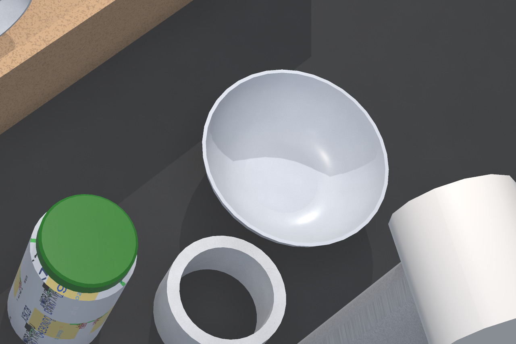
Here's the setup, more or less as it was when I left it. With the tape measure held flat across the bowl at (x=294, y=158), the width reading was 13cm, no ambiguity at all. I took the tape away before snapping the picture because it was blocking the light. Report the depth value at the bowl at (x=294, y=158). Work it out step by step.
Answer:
True size ≈ 13.0 cm (your figure)
Opposite edges: (211, 109), (378, 208)
Size in pixels = √((378 - 211)² + (208 - 109)²) = 194 px
Focal length ≈ 1470 px
Depth = focal length × true size / size in pixels = 1470 × 13.0 / 194 = 98.5 cm
